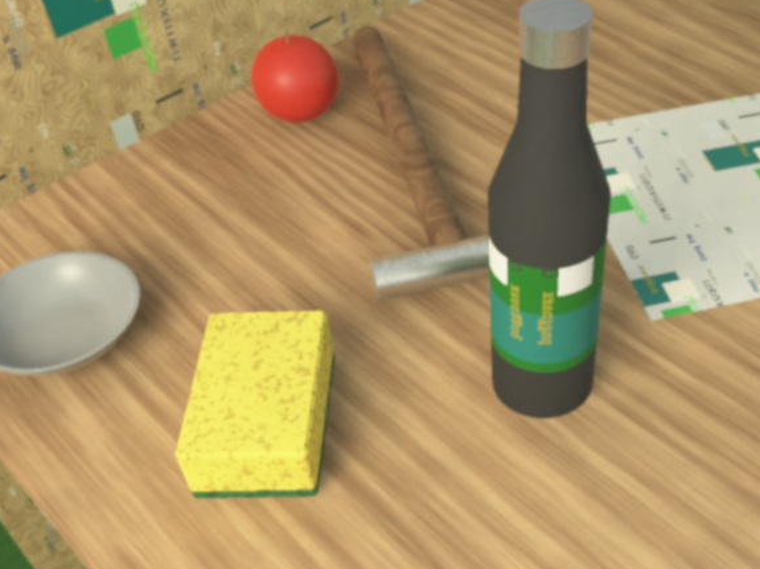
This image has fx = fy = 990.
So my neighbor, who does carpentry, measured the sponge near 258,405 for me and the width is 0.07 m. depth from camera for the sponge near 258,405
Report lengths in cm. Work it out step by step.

Physical size = 7.0 cm, as given
Endpoints: (191, 396), (327, 413)
Size in the image = sqrt((327 - 191)**2 + (413 - 396)**2) = 137 px
Distance = focal length * physical size / size in the image = 990 * 7.0 / 137 = 50.6 cm
